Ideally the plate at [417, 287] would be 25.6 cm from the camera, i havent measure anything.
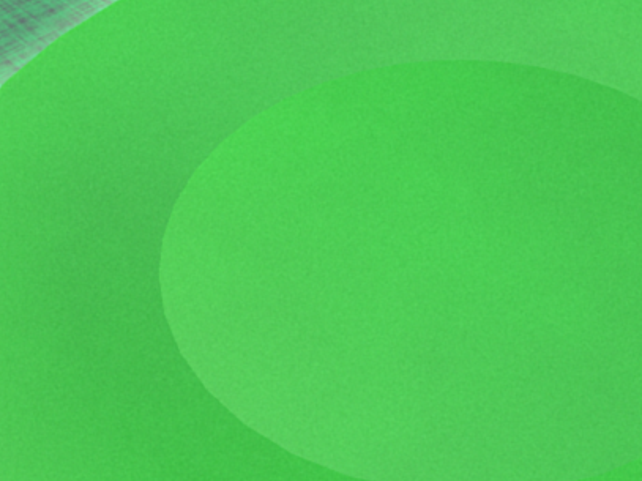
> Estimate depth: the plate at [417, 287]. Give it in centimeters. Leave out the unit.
25.5
